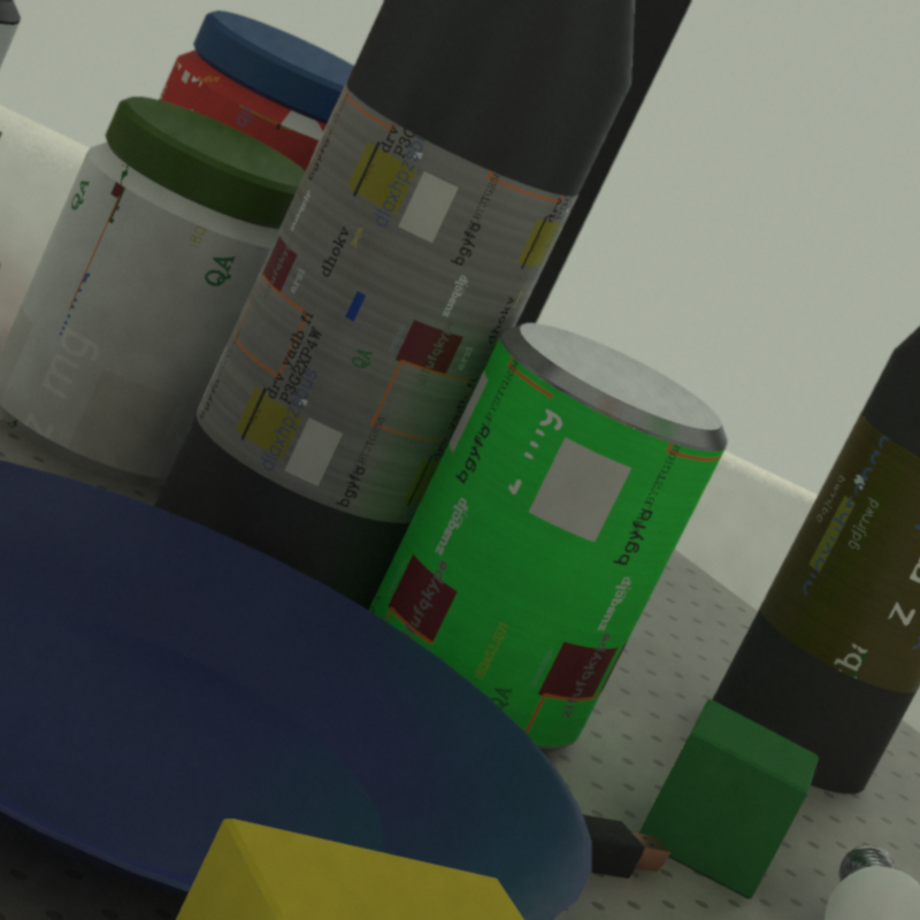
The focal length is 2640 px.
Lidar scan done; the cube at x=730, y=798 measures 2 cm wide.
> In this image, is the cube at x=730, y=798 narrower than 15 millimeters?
no
